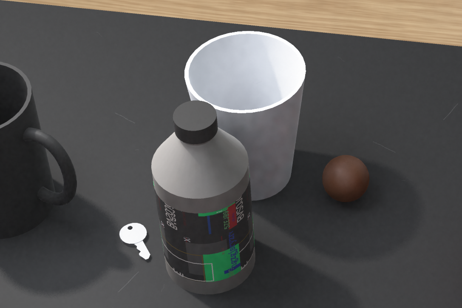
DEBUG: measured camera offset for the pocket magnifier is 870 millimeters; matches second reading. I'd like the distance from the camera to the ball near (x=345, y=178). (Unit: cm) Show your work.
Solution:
Real size ≈ 3.7 cm
Endpoints: (322, 178), (369, 178)
Apparent size = 369 - 322 = 47 px
Focal length ≈ 1320 px
Depth = focal length × real size / apparent size = 1320 × 3.7 / 47 = 103.9 cm
